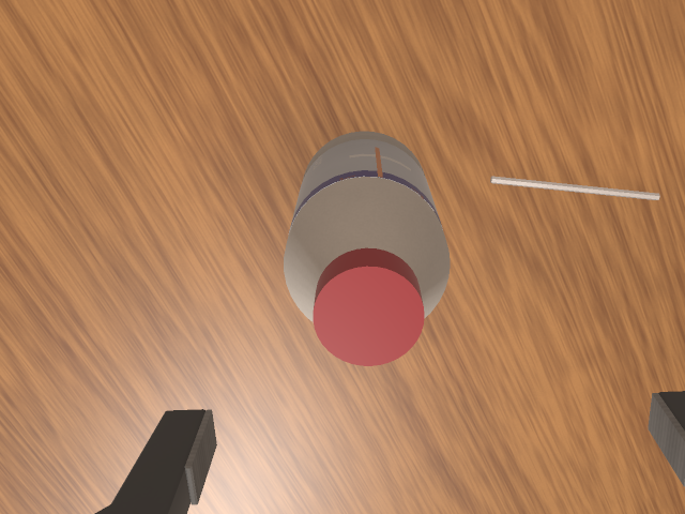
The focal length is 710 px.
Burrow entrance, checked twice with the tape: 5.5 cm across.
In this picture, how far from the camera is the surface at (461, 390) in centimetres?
Roughly 33.1 cm from the viewpoint.

